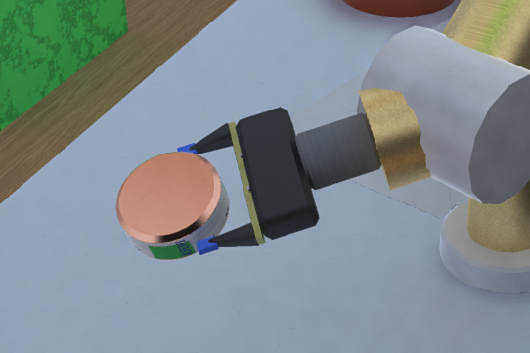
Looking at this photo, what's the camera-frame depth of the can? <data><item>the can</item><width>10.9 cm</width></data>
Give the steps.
Physical span: about 10.9 cm (from the question)
Opposite edges: (124, 230), (221, 181)
Span in the image = sqrt((221 - 124)^2 + (230 - 181)^2) = 109 px
Focal length: about 1260 px
Depth = focal length * physical span / span in the image = 1260 * 10.9 / 109 = 126.0 cm
